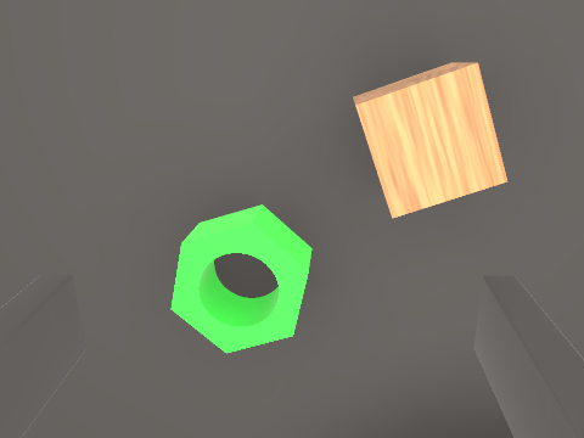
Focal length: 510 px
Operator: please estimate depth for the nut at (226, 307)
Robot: 17 centimetres
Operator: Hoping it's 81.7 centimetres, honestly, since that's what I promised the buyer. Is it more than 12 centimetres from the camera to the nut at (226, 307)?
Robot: yep
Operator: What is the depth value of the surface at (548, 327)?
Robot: 10.3 centimetres
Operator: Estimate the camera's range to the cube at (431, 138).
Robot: 12.8 centimetres
